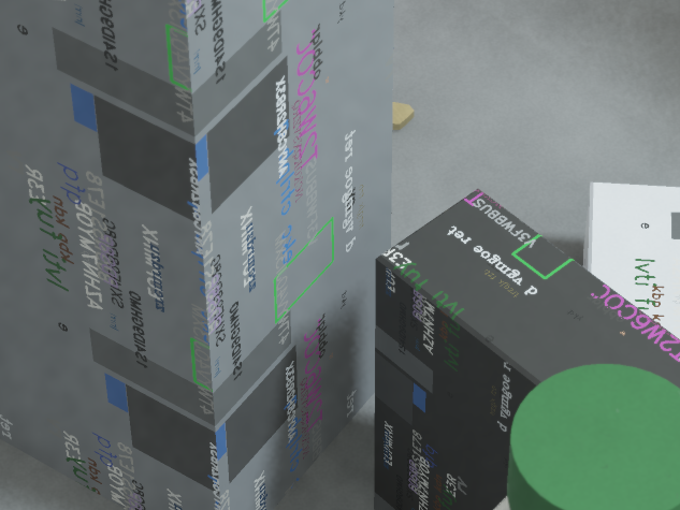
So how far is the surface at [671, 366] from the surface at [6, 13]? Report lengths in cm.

14.2cm

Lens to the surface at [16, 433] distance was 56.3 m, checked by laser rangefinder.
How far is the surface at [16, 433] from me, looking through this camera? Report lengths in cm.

It looks closer to 56.3cm, so I'd double-check that 56.3 m.

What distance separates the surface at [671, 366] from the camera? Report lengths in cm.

47.3cm

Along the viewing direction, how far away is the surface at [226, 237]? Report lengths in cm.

47.6cm

